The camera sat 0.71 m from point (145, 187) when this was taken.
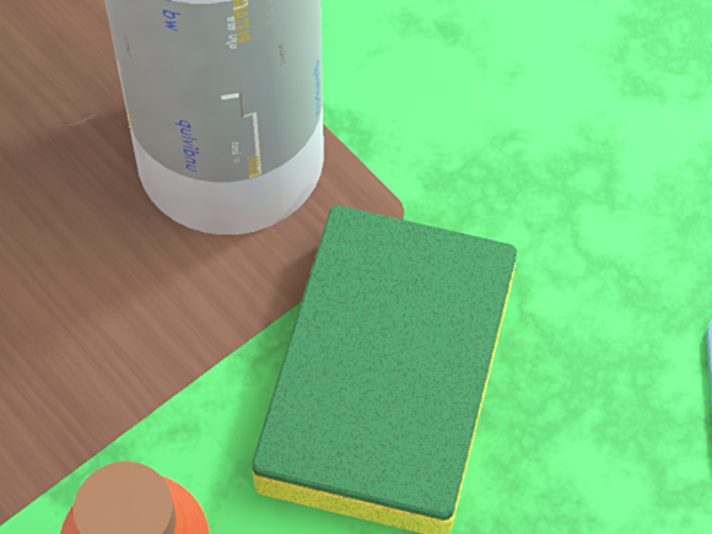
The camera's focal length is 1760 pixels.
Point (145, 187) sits 0.71 m from the camera.
